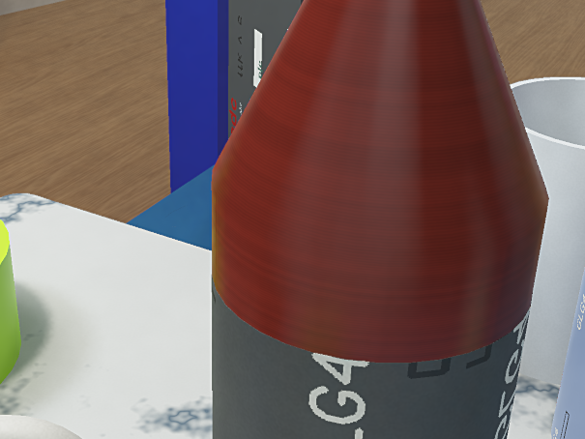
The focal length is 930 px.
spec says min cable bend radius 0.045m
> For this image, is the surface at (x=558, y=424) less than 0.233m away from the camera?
no
